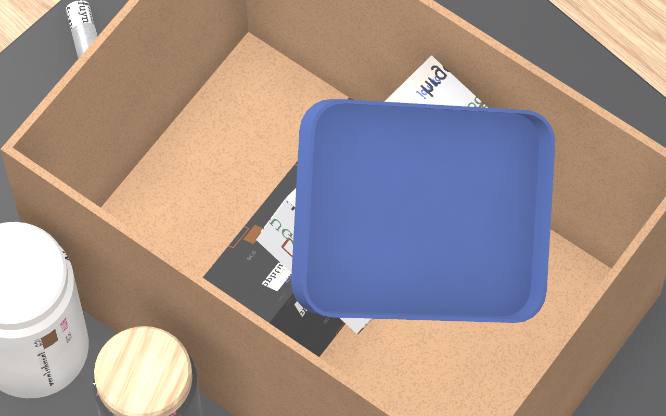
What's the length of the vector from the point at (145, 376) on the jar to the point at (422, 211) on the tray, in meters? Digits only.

0.22

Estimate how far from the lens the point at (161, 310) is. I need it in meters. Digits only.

1.83

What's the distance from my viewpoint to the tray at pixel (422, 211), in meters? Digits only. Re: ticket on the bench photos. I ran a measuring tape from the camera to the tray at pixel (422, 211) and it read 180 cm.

1.8

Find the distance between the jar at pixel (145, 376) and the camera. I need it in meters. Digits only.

1.83

